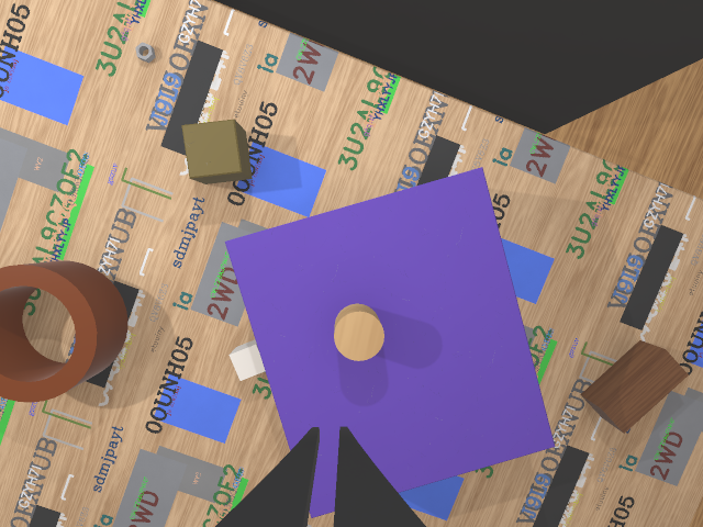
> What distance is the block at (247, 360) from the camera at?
Approximately 14 in.
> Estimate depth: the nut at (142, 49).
About 14 in from the camera.
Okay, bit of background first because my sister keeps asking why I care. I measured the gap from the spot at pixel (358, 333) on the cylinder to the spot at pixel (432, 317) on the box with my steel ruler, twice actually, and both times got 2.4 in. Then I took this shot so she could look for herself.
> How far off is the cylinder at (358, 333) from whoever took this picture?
The camera is 10.5 in from the cylinder at (358, 333).
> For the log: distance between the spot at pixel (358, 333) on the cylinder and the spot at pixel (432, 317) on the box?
From what you told me, 2.4 in.
